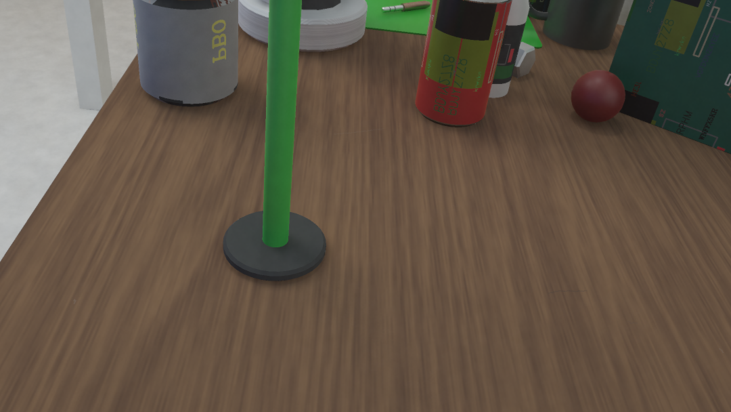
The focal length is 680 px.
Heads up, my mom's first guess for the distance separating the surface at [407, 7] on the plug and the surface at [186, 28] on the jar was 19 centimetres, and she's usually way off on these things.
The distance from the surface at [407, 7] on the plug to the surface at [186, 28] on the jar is 35.7 centimetres.
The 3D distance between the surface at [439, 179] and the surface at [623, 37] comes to 25.4 centimetres.
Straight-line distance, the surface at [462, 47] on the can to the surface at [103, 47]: 182.9 centimetres.
